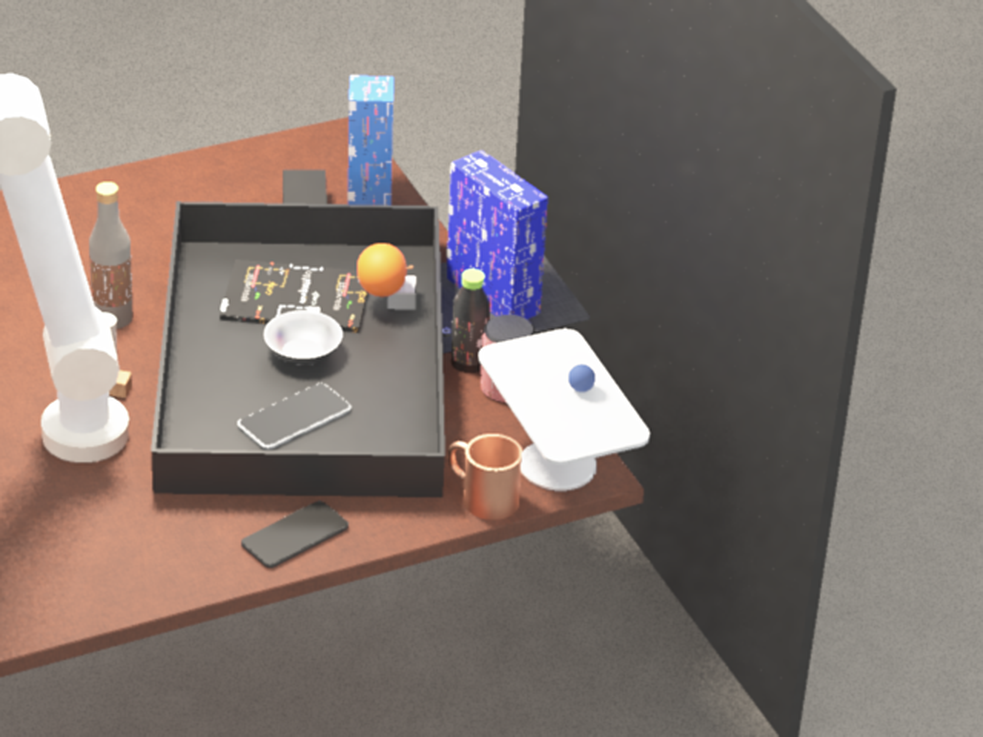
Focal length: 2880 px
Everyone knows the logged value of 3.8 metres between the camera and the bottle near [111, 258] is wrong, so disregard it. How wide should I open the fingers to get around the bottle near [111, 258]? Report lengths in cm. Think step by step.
Depth ≈ 418.5 cm
Edge pixels: (89, 256), (129, 254)
Span in the image = √((129 - 89)² + (256 - 254)²) = 40 px
Actual span = depth × span in the image / focal length = 418.5 × 40 / 2880 = 5.8 cm
